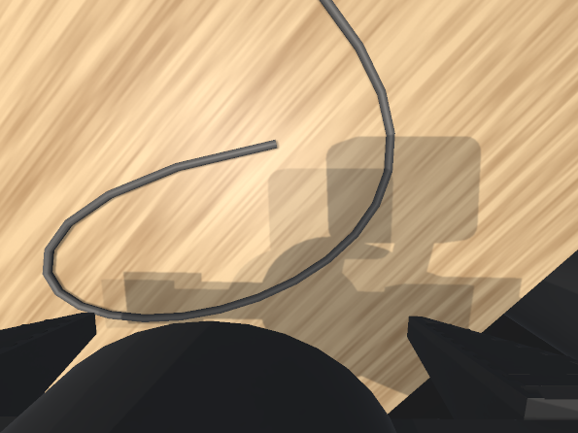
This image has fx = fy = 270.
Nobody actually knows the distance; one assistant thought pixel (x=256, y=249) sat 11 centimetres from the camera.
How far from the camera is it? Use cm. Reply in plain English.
Around 13.1 centimetres.
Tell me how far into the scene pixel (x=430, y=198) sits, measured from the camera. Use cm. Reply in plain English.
I'd say 12.7 centimetres.
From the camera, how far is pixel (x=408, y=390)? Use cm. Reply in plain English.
Maybe 14.4 centimetres.
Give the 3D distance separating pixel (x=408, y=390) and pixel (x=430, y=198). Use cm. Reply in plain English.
About 10.3 centimetres apart.
